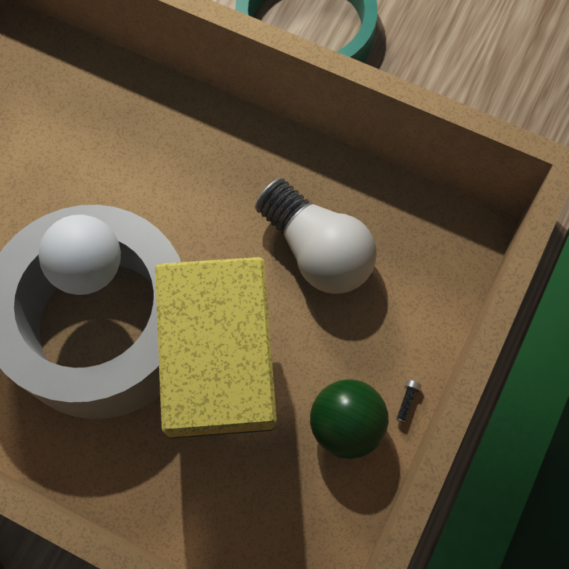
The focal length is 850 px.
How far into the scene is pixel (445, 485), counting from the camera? Somewhere near 47.7cm.
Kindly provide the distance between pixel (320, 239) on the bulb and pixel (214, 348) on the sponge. Approximately 9.5cm.
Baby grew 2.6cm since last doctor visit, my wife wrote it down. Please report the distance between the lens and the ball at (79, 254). Roughly 43.7cm.
